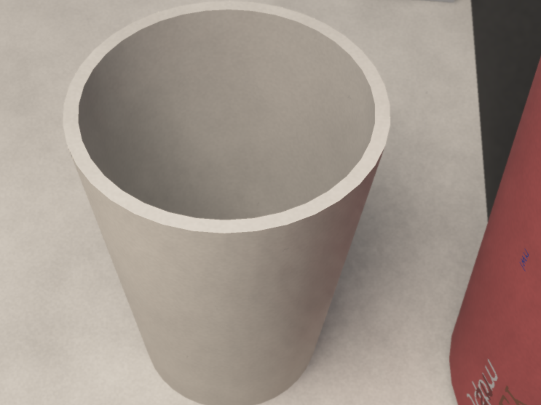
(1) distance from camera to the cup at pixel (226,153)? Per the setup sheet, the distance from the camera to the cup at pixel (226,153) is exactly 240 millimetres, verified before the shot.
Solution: 240 millimetres
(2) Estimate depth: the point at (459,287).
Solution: 270 millimetres
